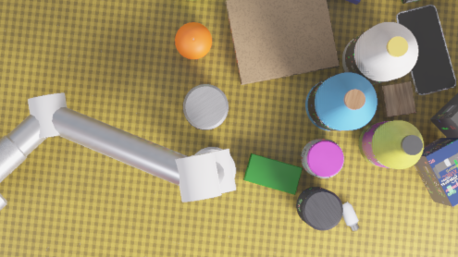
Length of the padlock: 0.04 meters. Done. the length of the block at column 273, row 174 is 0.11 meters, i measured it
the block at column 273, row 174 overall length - 0.11 meters
